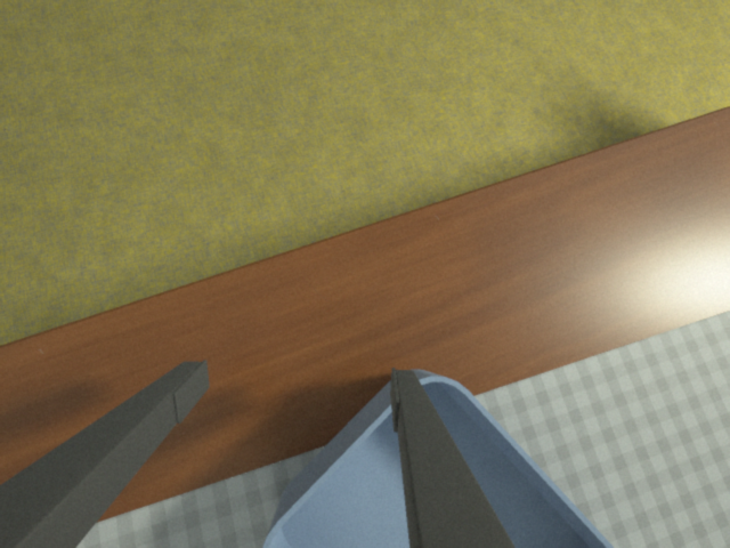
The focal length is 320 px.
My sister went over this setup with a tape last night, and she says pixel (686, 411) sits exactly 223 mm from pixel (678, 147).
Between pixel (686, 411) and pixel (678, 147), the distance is 223 mm.
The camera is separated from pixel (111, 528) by 191 mm.
